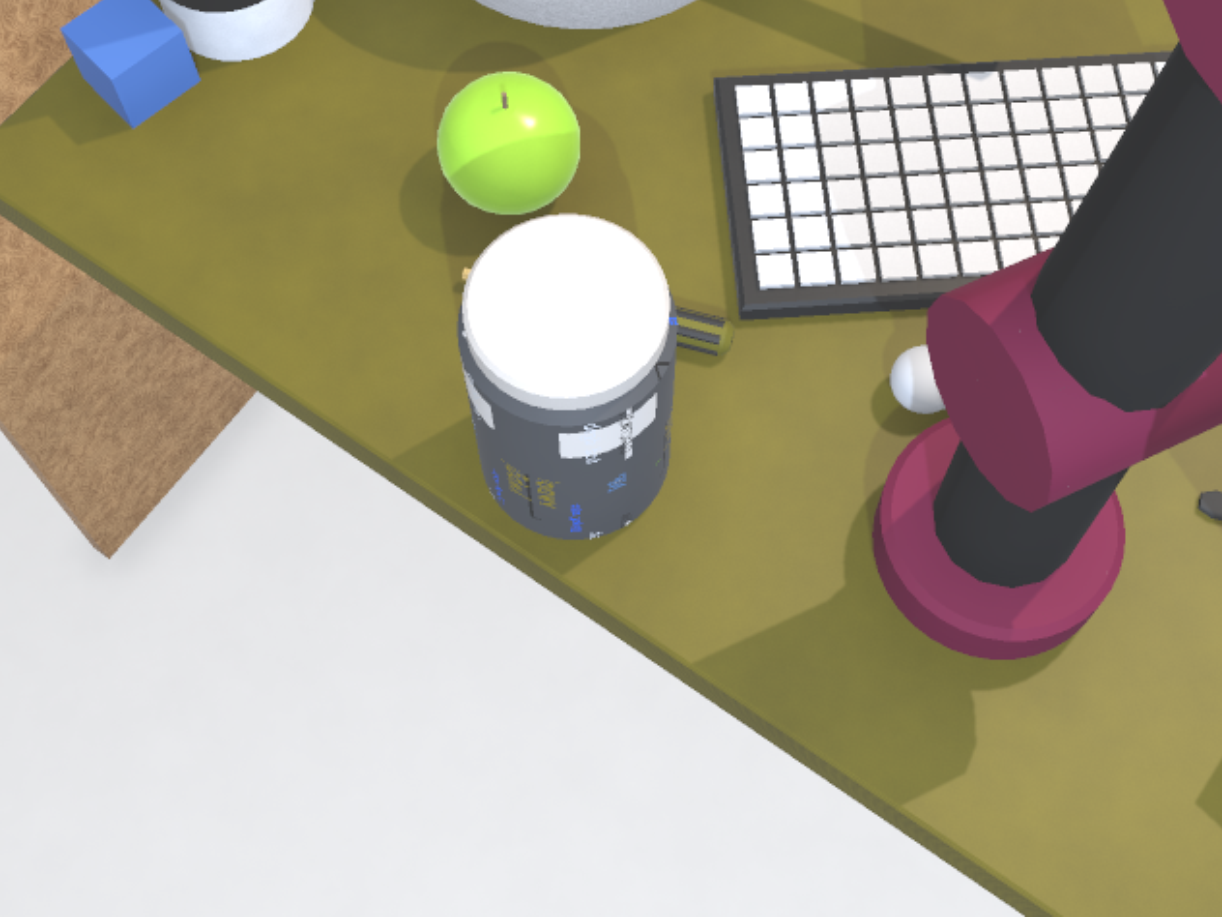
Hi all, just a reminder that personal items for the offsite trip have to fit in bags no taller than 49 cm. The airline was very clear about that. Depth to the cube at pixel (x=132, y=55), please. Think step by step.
Real size: about 4.9 cm
Edge pixels: (90, 83), (173, 23)
Apparent size = sqrt((173 - 90)^2 + (83 - 23)^2) = 102 px
Focal length: about 1740 px
Depth = focal length * real size / apparent size = 1740 * 4.9 / 102 = 83.6 cm
